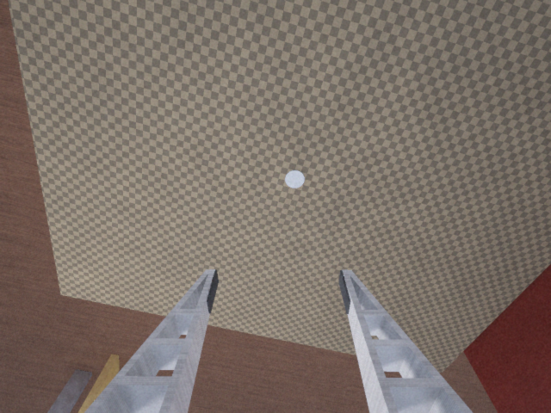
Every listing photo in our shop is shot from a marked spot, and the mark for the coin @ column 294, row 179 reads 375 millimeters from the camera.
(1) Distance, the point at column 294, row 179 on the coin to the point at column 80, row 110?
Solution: Roughly 276 millimeters.
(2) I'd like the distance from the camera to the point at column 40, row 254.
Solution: Roughly 1615 millimeters.
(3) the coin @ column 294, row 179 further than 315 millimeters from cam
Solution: Yes.
